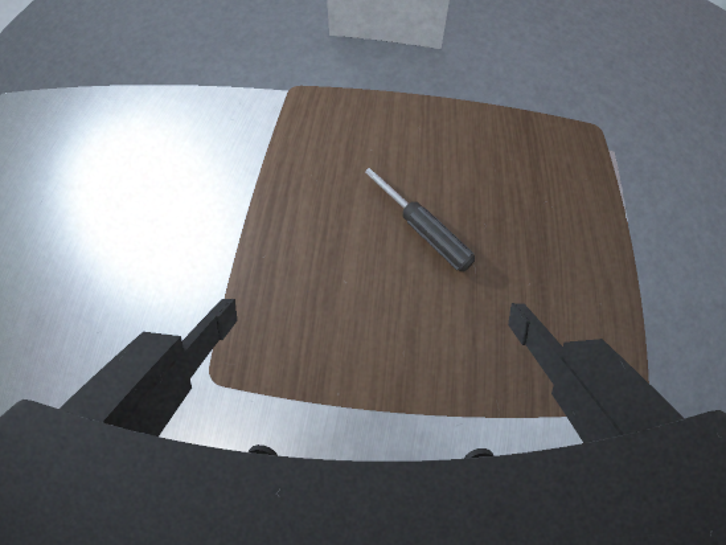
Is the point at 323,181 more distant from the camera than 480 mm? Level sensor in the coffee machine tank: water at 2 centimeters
no
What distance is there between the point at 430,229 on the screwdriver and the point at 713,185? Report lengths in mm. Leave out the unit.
2106
